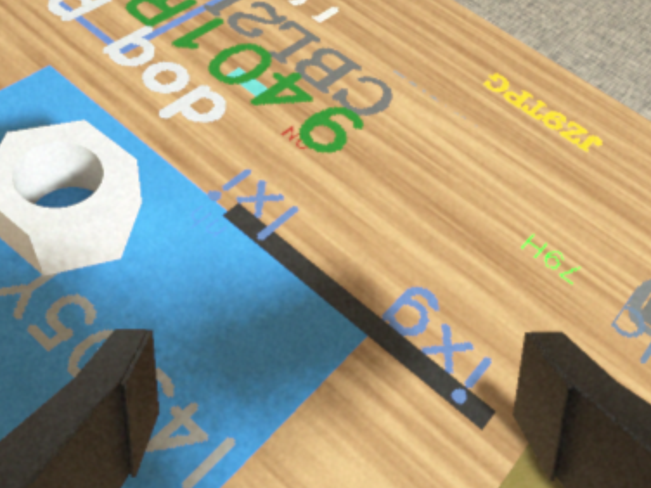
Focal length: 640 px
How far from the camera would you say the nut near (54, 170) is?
about 19.5cm
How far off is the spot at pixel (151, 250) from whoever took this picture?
about 19.4cm
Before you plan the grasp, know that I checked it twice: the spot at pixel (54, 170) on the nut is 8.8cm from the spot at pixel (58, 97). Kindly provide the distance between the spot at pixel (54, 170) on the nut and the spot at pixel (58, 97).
8.8cm
